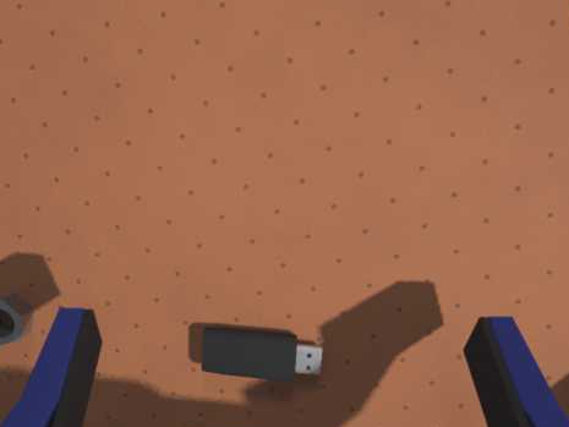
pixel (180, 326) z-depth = 15.3 centimetres
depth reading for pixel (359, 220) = 14.3 centimetres
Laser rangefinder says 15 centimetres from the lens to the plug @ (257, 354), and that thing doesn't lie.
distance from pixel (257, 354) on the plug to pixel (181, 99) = 7.1 centimetres
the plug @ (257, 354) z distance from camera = 15 centimetres
